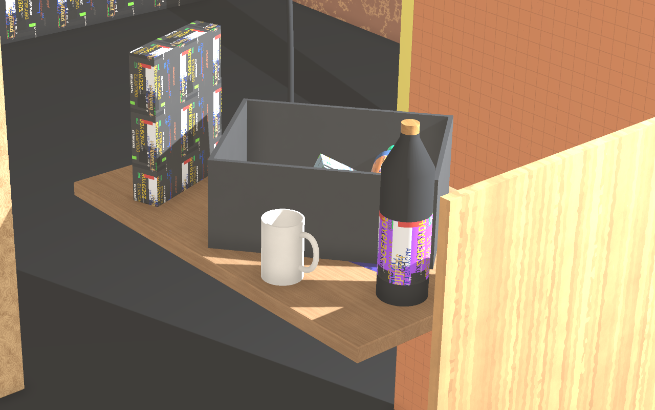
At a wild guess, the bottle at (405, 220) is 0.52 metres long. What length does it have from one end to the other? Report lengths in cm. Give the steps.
Depth ~ 252.4 cm
Edge pixels: (400, 306), (411, 119)
Size in pixels = sqrt((411 - 400)**2 + (306 - 119)**2) = 187 px
Focal length ~ 1550 px
Physical size = depth * size in pixels / focal length = 252.4 * 187 / 1550 = 30.5 cm
